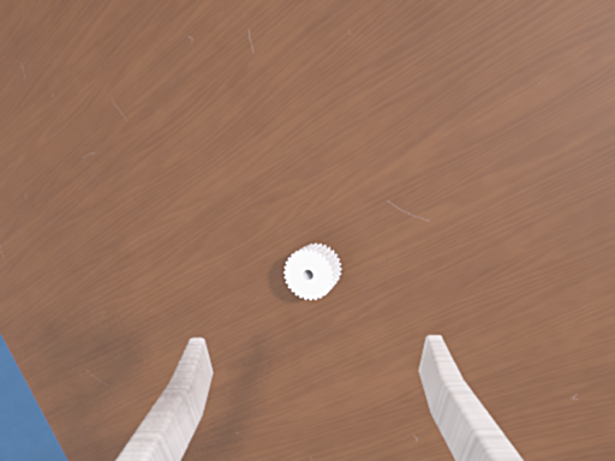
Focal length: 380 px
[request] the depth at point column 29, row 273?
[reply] 14 inches.
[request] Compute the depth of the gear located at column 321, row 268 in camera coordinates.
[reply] 9.3 inches.
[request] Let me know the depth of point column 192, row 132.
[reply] 10.9 inches.
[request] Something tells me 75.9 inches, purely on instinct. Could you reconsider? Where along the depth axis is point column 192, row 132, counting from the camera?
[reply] 10.9 inches.
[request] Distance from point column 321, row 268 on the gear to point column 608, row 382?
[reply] 6.9 inches.
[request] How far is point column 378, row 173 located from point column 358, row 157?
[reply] 0.6 inches.
